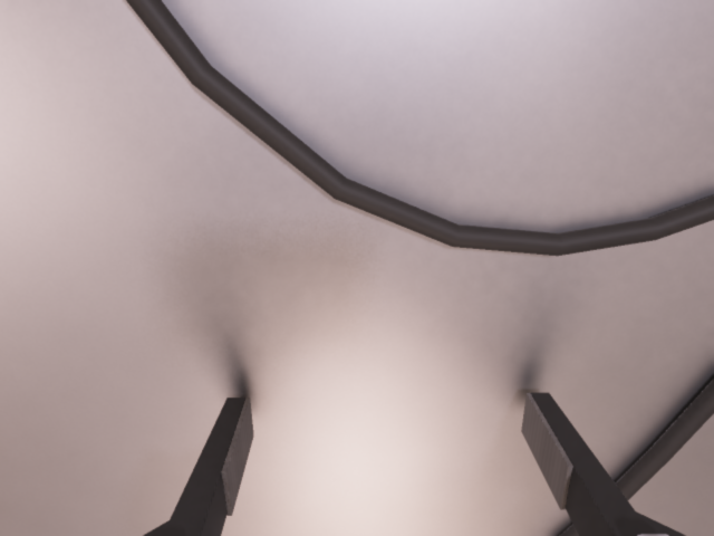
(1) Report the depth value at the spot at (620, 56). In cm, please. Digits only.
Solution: 10.5
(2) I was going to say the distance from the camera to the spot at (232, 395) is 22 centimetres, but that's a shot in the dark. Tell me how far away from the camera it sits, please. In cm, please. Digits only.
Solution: 14
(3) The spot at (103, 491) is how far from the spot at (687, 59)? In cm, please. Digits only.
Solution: 20.1
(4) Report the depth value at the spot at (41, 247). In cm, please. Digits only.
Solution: 12
